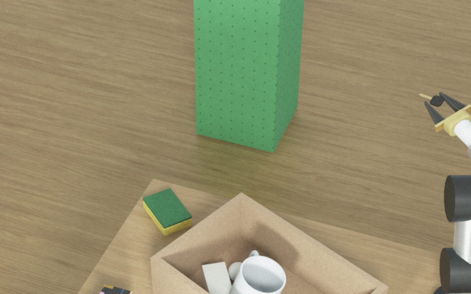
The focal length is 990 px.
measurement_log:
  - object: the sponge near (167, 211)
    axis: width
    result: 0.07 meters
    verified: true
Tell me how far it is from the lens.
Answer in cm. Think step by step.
True span = 7.0 cm (given)
Opposite edges: (153, 221), (180, 201)
Span in pixels = √((180 − 153)² + (221 − 201)²) = 34 px
Distance = focal length × true span / span in pixels = 990 × 7.0 / 34 = 203.8 cm
